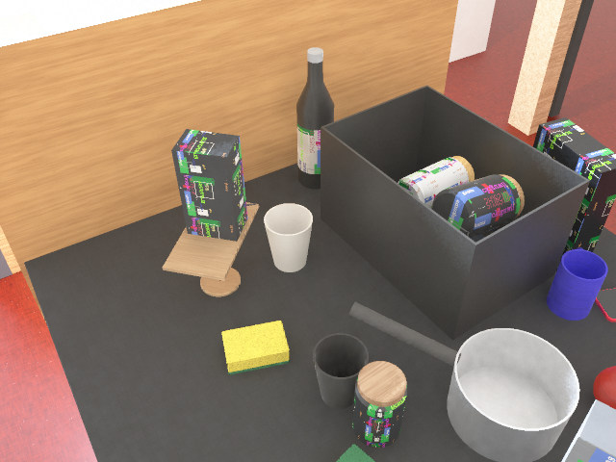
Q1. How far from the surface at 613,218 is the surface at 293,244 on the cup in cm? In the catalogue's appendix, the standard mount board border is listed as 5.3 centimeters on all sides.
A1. Straight-line distance, the surface at 293,244 on the cup to the surface at 613,218: 205.6 centimeters.

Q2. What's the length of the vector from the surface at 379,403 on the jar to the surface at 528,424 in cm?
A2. Between the surface at 379,403 on the jar and the surface at 528,424, the distance is 25.8 centimeters.

